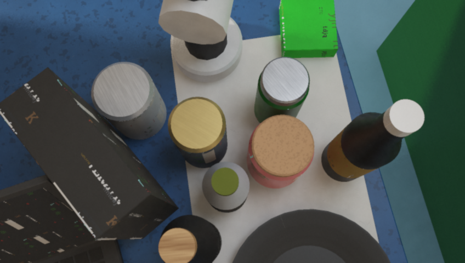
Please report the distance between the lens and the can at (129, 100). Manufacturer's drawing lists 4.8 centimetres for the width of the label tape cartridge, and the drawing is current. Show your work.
Actual size ≈ 7.1 cm
Edge pixels: (109, 122), (151, 79)
Size in the image = √((151 - 109)² + (122 - 79)²) = 60 px
Focal length ≈ 440 px
Depth = focal length × actual size / size in the image = 440 × 7.1 / 60 = 52.1 cm
